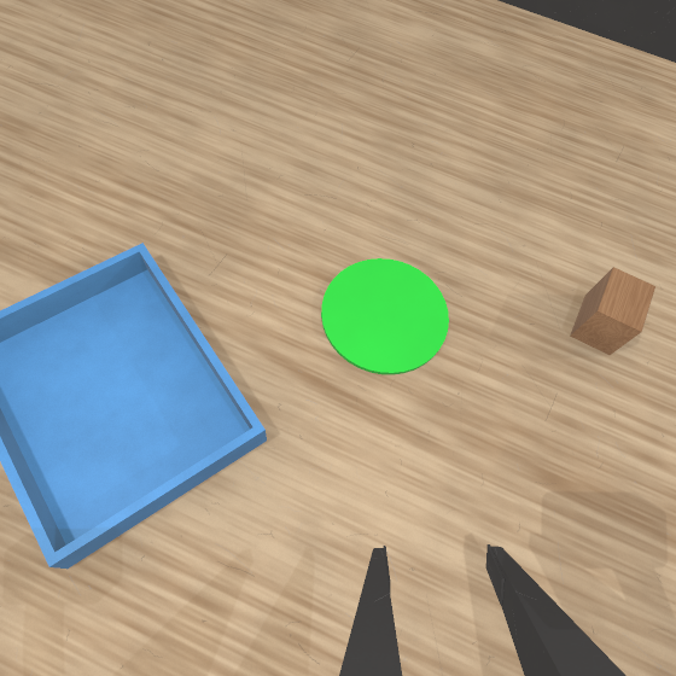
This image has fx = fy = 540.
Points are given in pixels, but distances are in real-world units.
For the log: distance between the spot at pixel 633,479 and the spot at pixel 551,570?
0.086 m
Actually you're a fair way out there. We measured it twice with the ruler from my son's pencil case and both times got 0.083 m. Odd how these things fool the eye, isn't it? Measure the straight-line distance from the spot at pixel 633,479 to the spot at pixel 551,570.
0.083 m
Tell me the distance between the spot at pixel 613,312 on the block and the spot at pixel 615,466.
0.1 m
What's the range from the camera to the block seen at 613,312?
0.354 m
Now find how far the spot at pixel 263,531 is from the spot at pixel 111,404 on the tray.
0.123 m
